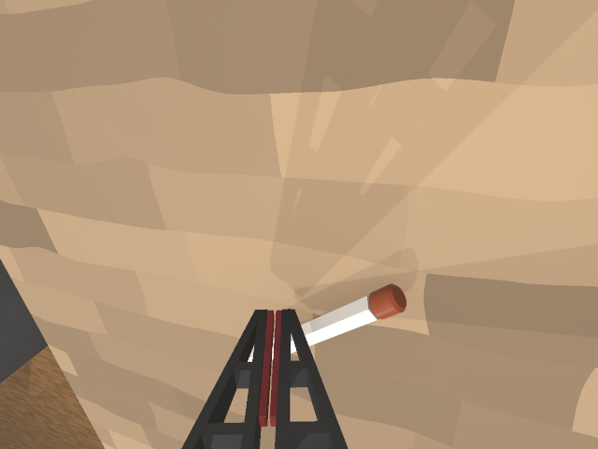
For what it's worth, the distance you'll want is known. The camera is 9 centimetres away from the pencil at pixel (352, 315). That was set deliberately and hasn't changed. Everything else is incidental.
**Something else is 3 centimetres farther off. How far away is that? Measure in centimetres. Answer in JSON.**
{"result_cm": 12}

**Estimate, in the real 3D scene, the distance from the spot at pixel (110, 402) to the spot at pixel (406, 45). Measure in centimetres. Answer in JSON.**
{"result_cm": 20.3}

